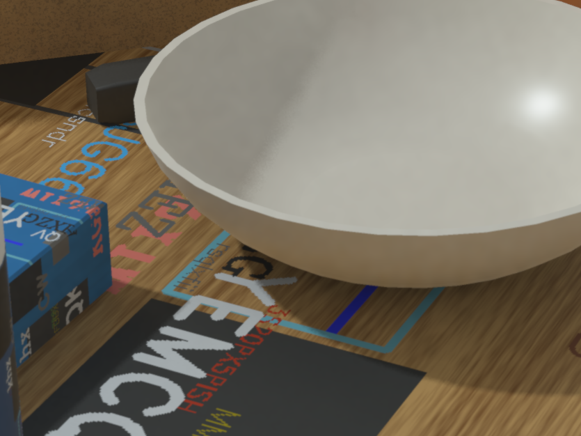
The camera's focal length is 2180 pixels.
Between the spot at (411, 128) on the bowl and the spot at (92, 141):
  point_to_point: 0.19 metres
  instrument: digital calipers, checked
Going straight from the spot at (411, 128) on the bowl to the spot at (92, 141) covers 0.19 metres.
